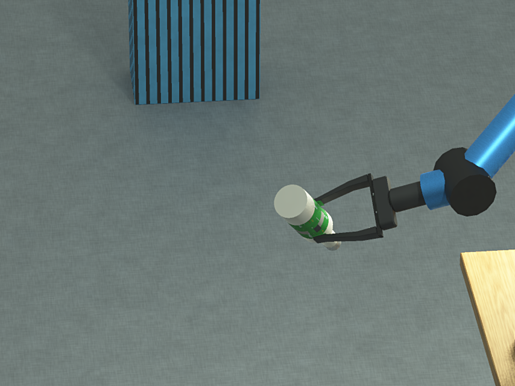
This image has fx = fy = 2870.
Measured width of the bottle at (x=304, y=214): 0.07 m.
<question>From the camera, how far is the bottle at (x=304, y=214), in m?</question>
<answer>approx. 5.81 m</answer>
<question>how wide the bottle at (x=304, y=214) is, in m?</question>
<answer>0.07 m</answer>
